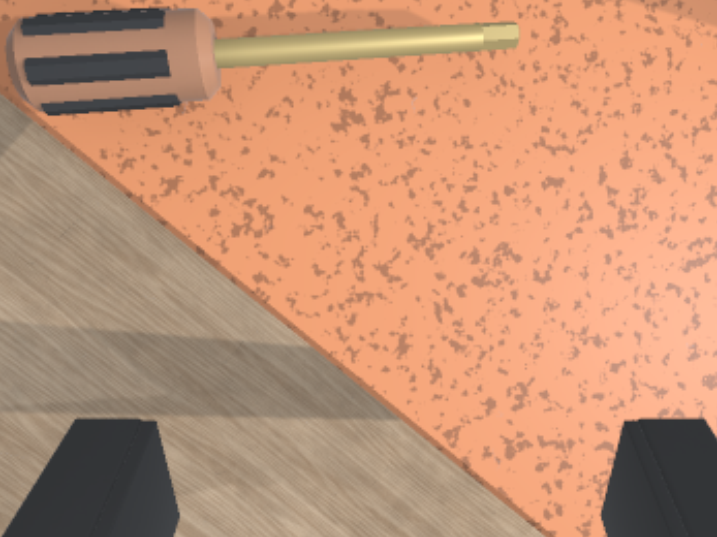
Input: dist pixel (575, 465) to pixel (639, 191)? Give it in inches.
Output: 3.3 inches.
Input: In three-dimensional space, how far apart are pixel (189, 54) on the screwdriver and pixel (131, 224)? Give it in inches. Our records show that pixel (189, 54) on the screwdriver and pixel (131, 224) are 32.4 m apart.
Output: 32.4 m can't be right. It looks like about 32.4 inches.
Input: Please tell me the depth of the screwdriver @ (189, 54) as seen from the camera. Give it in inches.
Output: 6.2 inches.
